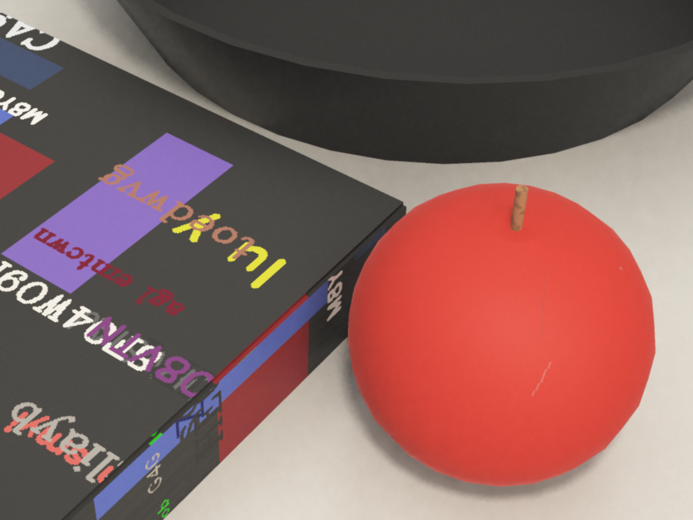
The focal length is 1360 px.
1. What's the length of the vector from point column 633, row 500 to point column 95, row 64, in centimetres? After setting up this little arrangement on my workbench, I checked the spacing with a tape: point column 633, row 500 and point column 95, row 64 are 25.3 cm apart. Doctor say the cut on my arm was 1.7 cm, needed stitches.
25.3 cm
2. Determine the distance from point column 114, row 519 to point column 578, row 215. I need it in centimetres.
Approx. 15.7 cm
